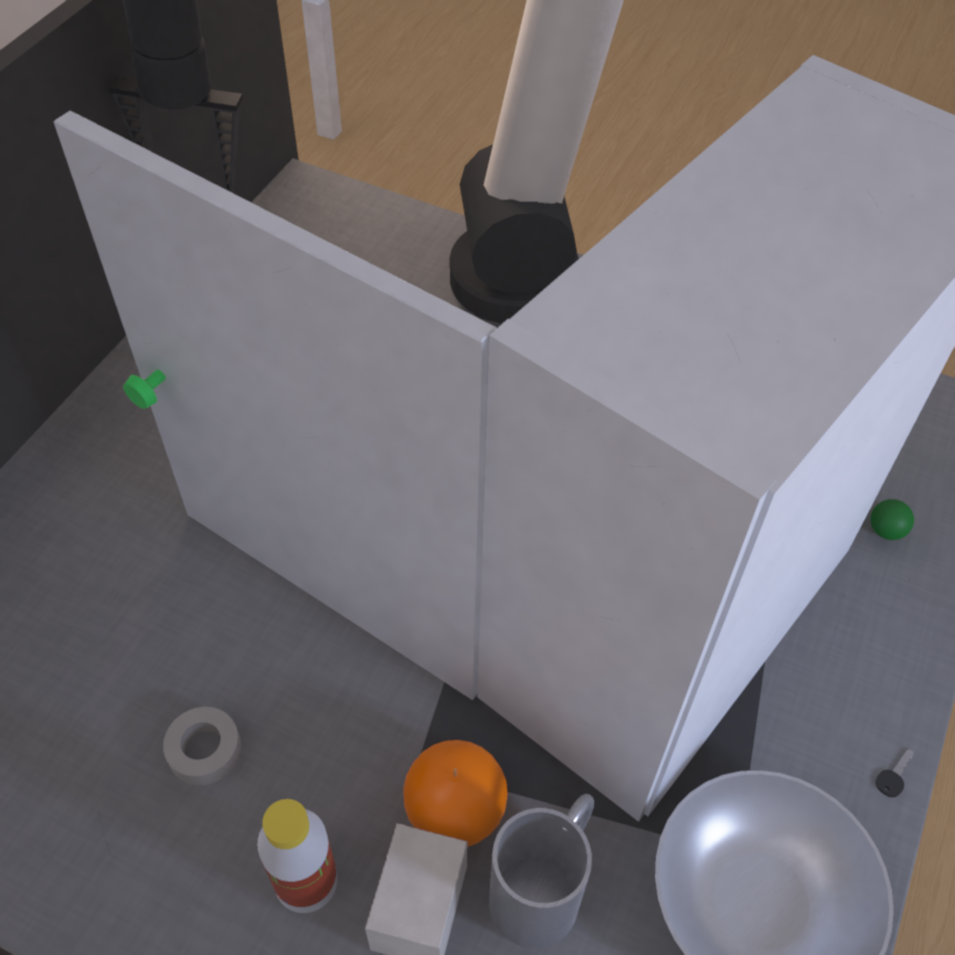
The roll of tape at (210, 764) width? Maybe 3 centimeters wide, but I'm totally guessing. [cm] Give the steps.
Depth ≈ 88.7 cm
Endpoints: (168, 762), (236, 728)
Size in the image = sqrt((236 - 168)^2 + (762 - 728)^2) = 76 px
Focal length ≈ 1100 px
Real size = depth * size in the image / focal length = 88.7 * 76 / 1100 = 6.1 cm
